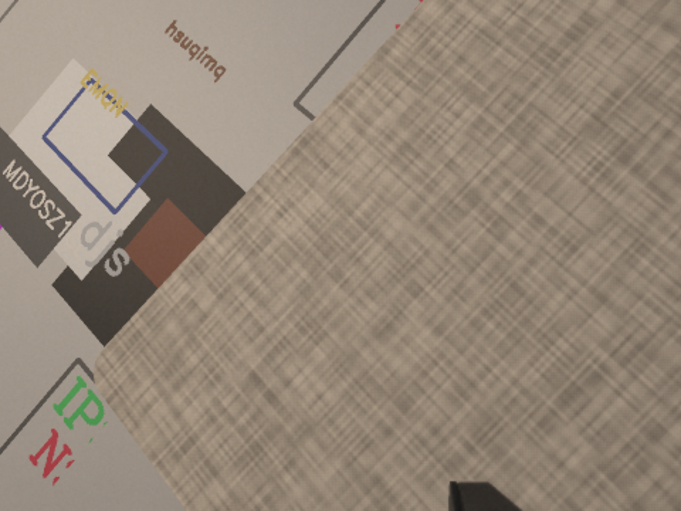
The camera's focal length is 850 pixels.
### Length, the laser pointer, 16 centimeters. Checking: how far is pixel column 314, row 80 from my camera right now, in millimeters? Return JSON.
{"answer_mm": 239}

